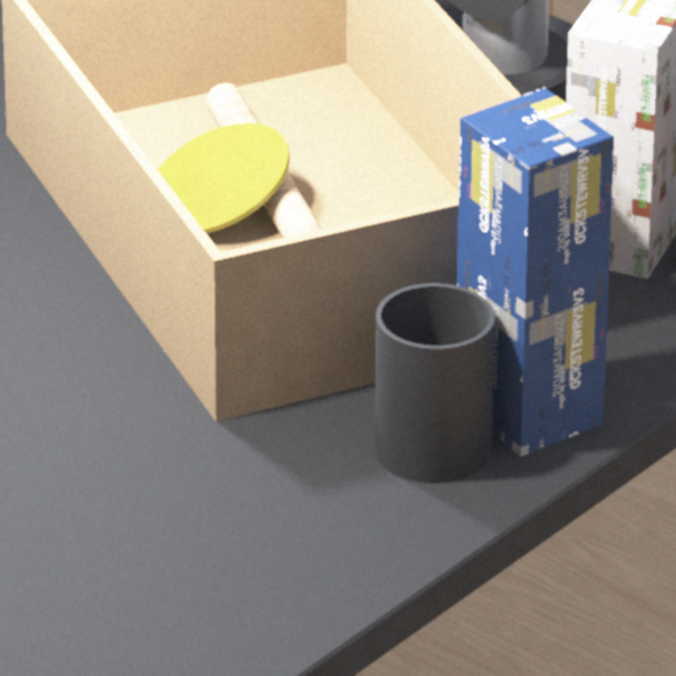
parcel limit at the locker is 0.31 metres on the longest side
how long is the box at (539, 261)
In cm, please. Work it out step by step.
Depth ≈ 300.6 cm
Edge pixels: (528, 452), (538, 90)
Span in the image = √((538 - 528)² + (452 - 90)²) = 362 px
Focal length ≈ 4860 px
Physical span = depth · span in the image / focal length = 300.6 · 362 / 4860 = 22.4 cm
